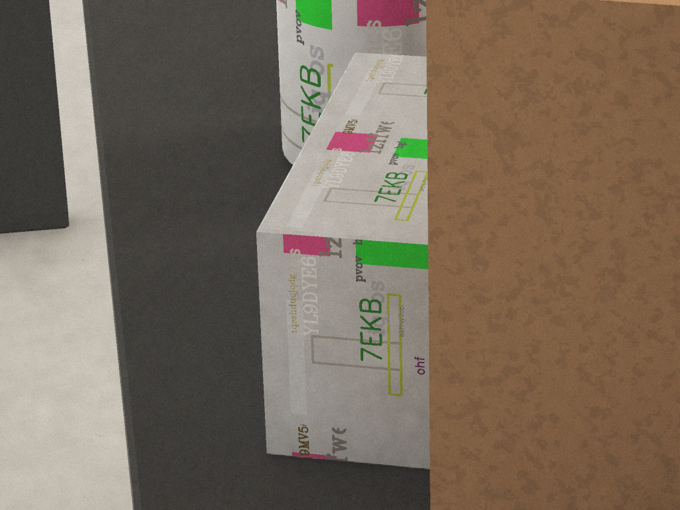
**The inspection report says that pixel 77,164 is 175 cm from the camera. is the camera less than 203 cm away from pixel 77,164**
yes

